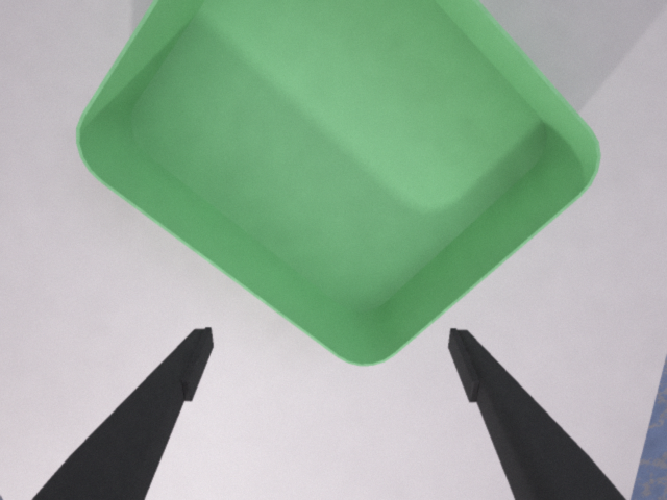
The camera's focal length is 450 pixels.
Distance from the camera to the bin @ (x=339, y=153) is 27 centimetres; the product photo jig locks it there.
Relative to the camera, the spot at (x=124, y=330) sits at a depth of 33 centimetres.
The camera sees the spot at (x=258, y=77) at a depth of 25 centimetres.
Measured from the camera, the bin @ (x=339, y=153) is 27 centimetres away.
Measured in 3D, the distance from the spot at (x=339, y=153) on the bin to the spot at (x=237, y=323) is 14 centimetres.
